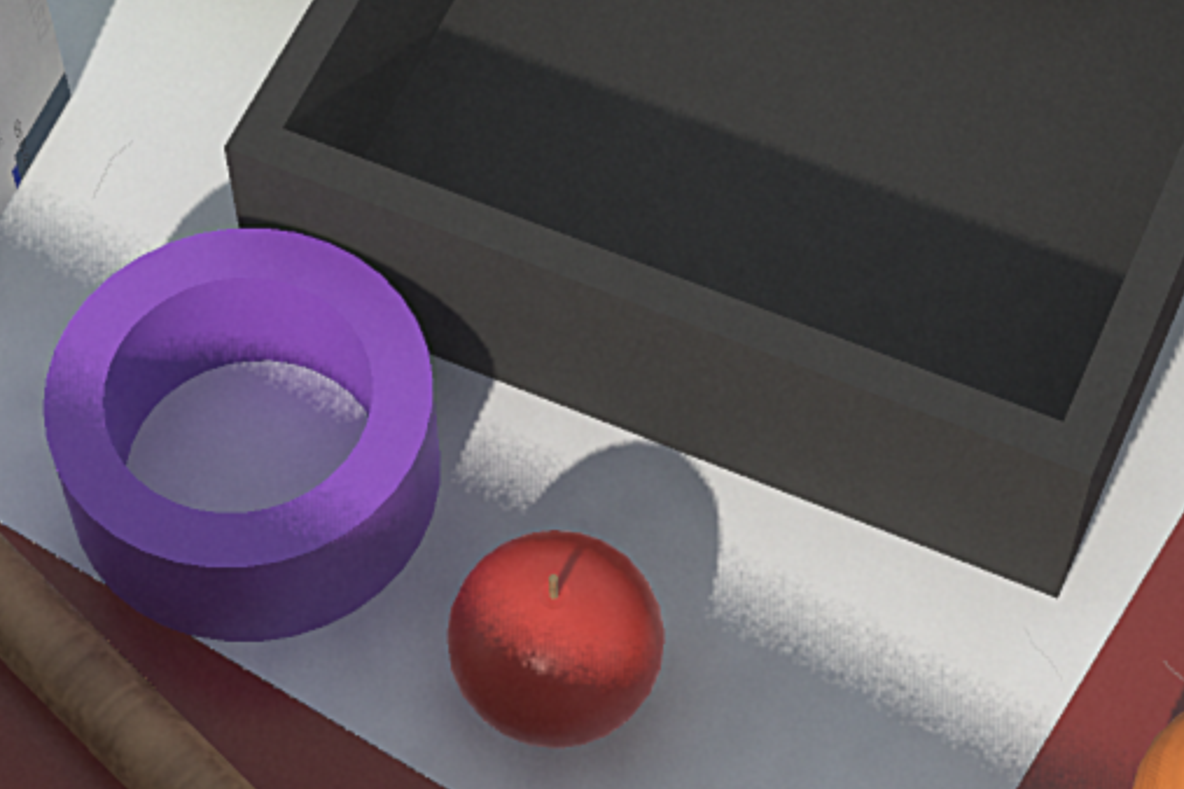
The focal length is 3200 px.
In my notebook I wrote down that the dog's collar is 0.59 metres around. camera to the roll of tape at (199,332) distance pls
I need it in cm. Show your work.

Actual span ≈ 10.7 cm
Edges: (63, 493), (430, 376)
Span in the image = √((430 - 63)² + (493 - 376)²) = 385 px
Distance from the camera = focal length × actual span / span in the image = 3200 × 10.7 / 385 = 88.9 cm
